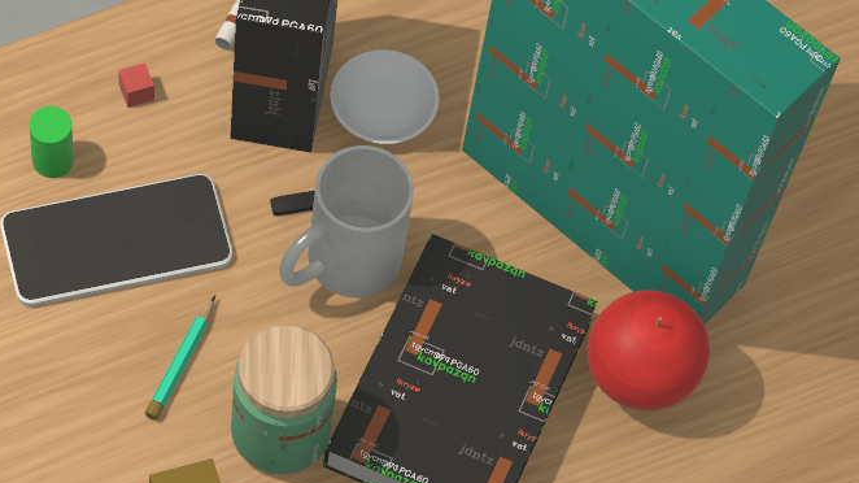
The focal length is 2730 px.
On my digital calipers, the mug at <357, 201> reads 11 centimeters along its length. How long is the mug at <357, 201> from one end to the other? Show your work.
Actual size = 11.0 cm (from the question)
There's nothing to calculate: the length is 11.0 cm.
